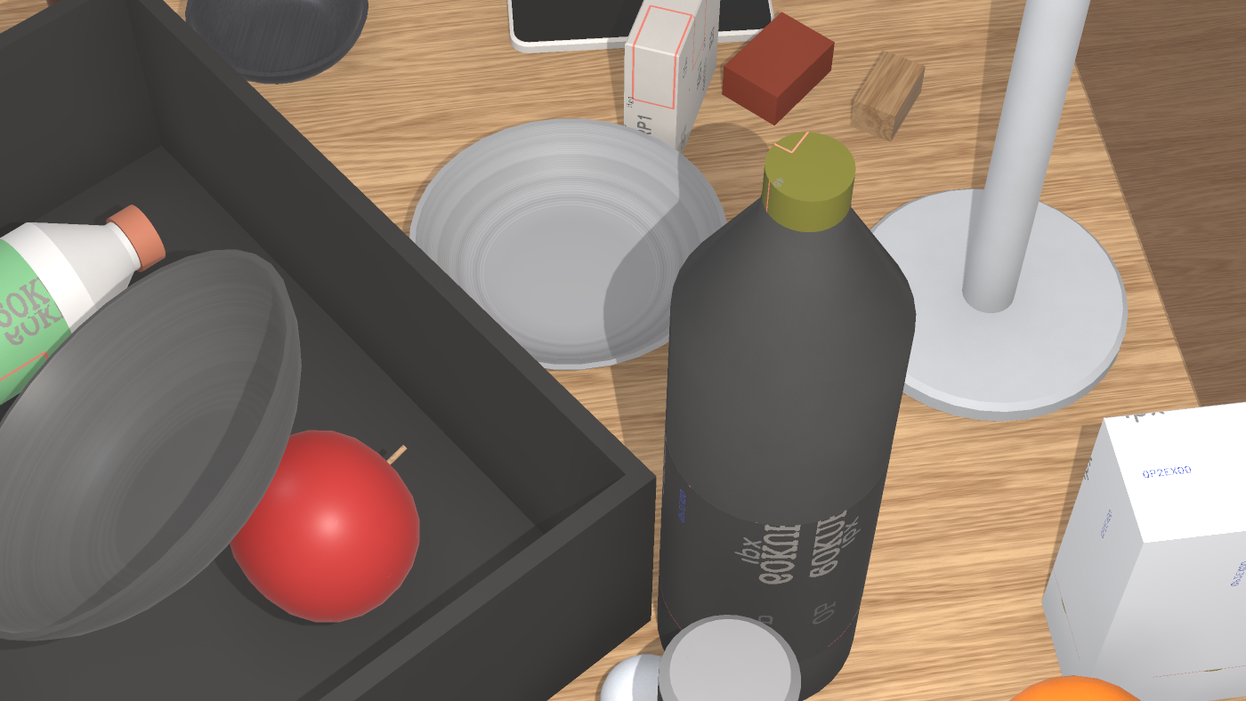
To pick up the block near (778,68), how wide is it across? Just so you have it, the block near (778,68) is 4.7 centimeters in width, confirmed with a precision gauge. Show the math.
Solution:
Real size: about 4.7 cm (given)
Answer: 4.7 cm
